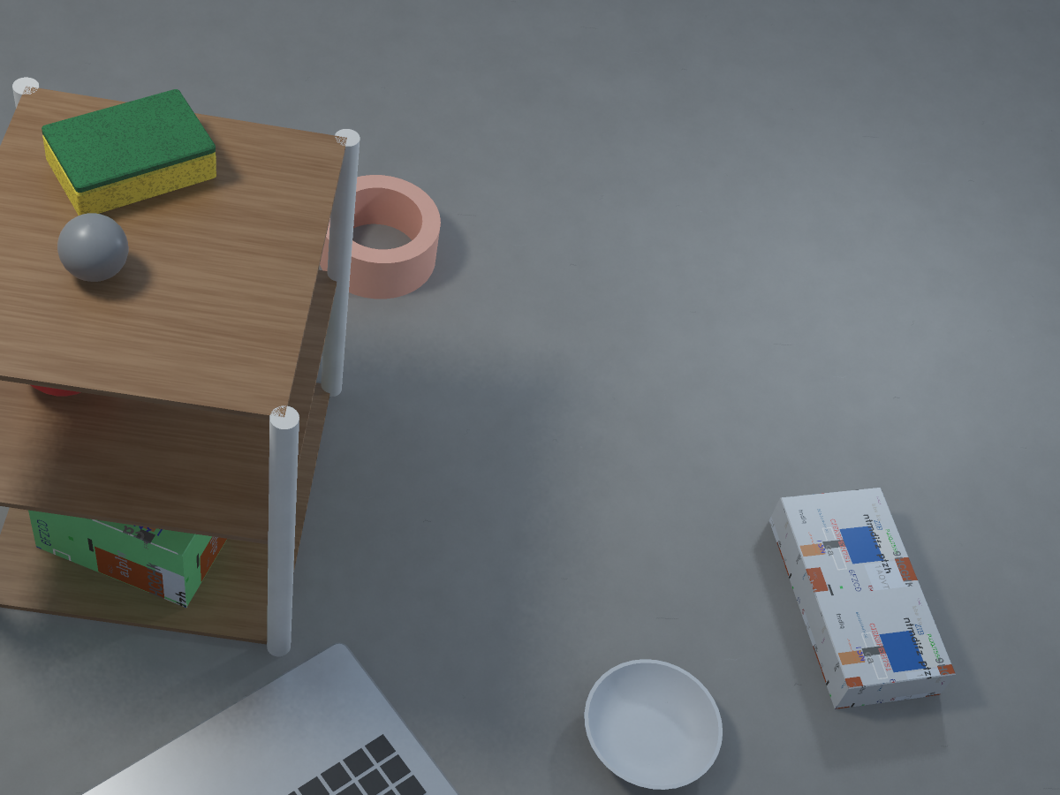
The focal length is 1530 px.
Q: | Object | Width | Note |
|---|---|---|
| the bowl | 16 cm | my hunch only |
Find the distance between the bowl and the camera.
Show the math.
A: Real span ~ 10.4 cm
Edge pixels: (603, 674), (703, 774)
Span in pixels = sqrt((703 - 603)**2 + (774 - 674)**2) = 141 px
Depth = focal length * real span / span in pixels = 1530 * 10.4 / 141 = 112.9 cm
